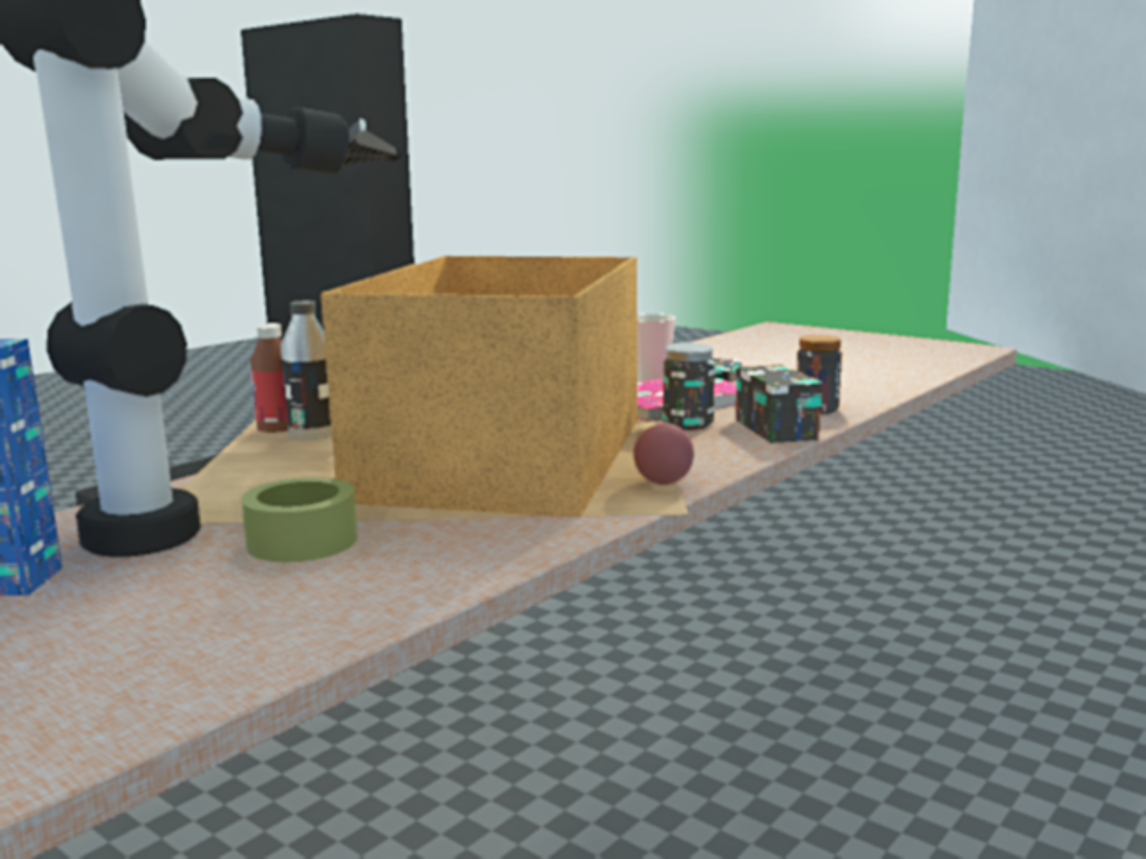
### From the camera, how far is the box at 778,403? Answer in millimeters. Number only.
1291

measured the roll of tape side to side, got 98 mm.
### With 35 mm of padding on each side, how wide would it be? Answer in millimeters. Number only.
168

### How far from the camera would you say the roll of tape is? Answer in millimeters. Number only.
939

